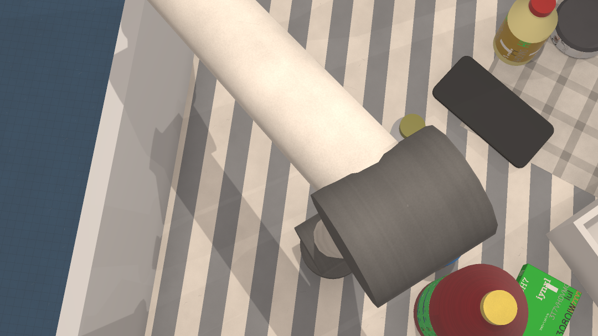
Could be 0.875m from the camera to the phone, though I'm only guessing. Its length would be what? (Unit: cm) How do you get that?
Depth ~ 106.6 cm
Edges: (448, 72), (538, 150)
Size in pixels = sqrt((538 - 448)**2 + (150 - 72)**2) = 119 px
Focal length ~ 790 px
True size = depth * size in pixels / focal length = 106.6 * 119 / 790 = 16.1 cm
